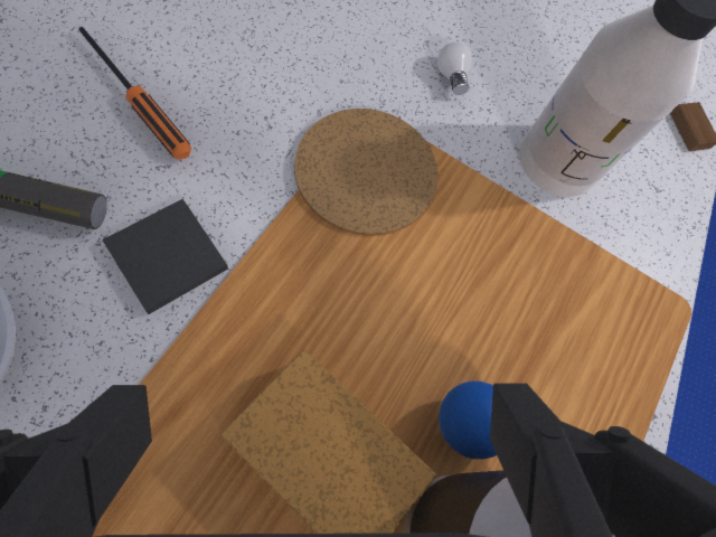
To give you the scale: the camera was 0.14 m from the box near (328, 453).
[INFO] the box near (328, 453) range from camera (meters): 0.14
